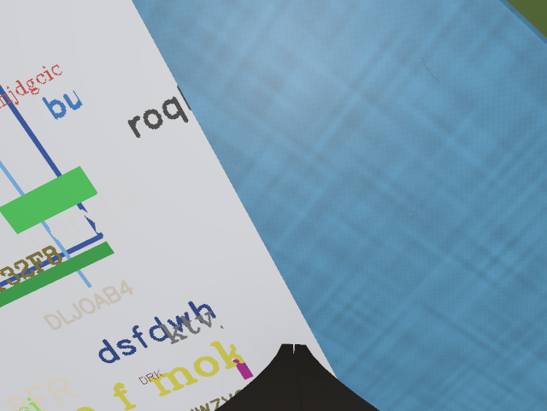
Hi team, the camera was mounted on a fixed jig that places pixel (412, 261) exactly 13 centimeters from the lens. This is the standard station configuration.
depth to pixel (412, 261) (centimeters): 13
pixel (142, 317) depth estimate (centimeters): 14
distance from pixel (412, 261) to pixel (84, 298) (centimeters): 11
